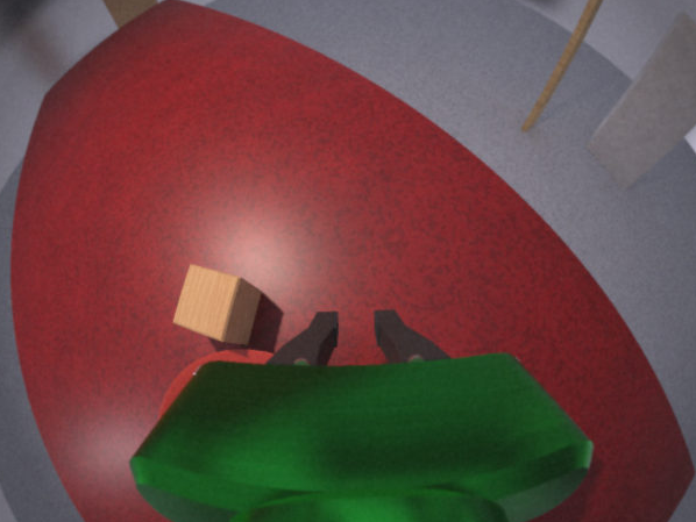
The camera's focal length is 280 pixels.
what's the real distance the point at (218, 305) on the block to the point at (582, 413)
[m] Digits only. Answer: 0.293
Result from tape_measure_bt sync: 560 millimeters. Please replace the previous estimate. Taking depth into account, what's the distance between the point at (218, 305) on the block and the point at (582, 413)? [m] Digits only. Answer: 0.56
